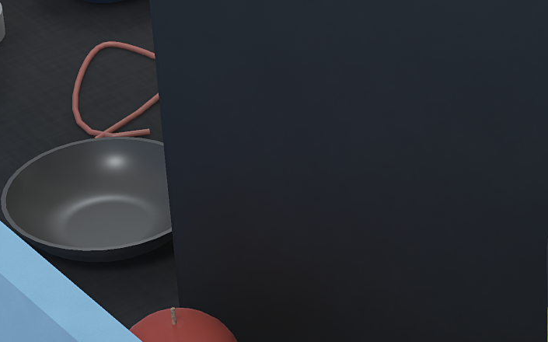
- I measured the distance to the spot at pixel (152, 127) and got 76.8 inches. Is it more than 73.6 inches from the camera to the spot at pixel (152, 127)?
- Yes
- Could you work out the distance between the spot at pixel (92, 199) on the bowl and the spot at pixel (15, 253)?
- 25.4 inches
